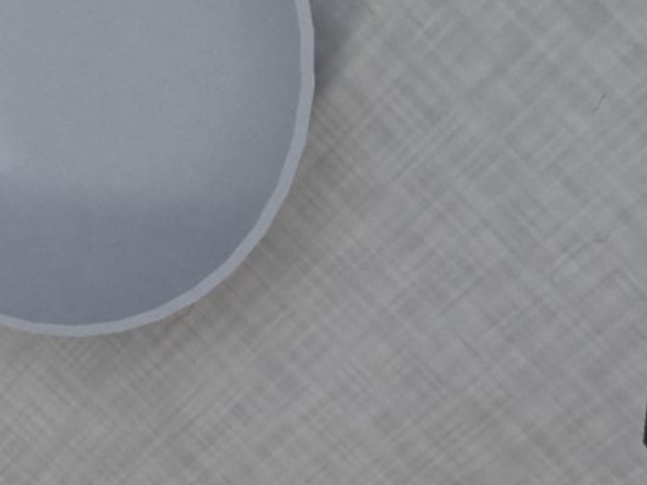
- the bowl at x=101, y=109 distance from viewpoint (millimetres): 212
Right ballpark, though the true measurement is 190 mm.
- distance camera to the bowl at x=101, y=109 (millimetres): 190
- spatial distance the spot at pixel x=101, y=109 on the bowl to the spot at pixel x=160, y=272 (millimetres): 48
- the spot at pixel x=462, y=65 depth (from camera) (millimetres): 170
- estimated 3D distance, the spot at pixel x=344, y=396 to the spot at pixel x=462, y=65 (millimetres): 93
